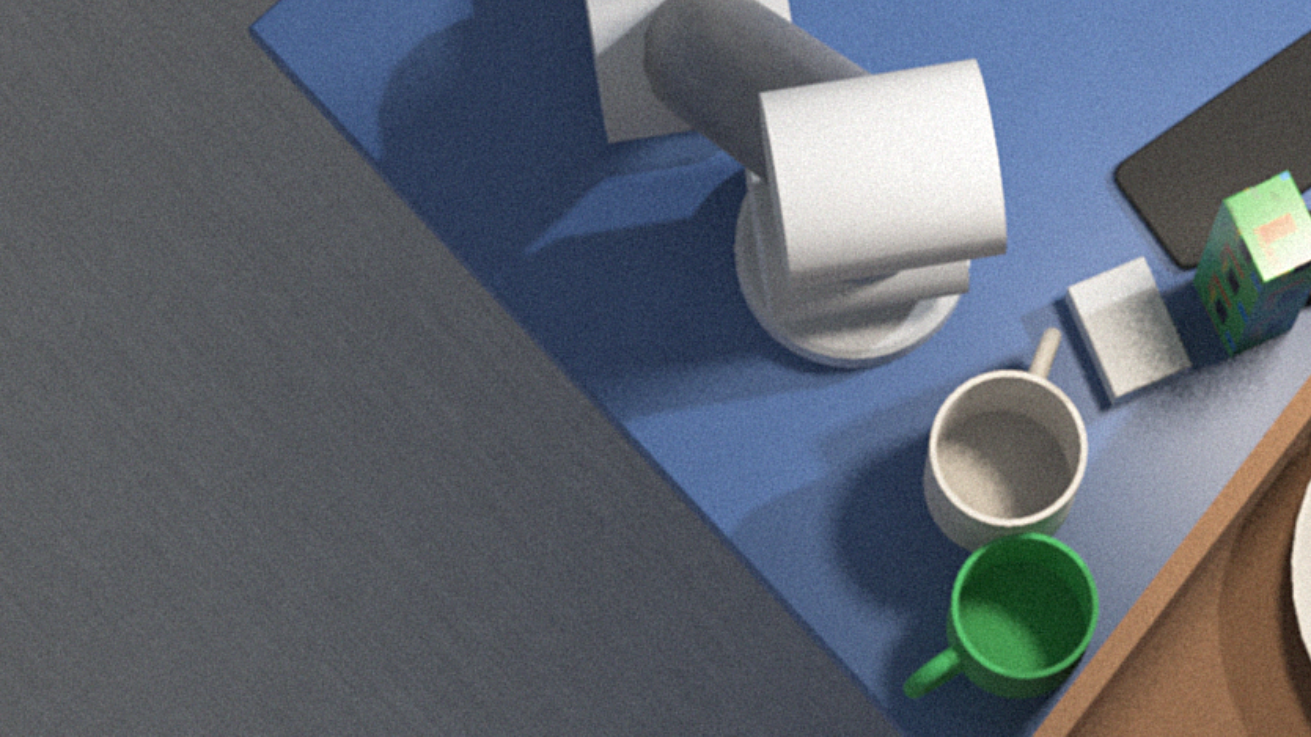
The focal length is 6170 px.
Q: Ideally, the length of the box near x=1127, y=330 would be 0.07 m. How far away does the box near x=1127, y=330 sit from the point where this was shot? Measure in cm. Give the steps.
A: Physical span ≈ 6.8 cm
Opposite edges: (1103, 274), (1153, 387)
Apparent span = √((1153 - 1103)² + (387 - 274)²) = 124 px
Distance from the camera = focal length · physical span / apparent span = 6170 · 6.8 / 124 = 338.4 cm
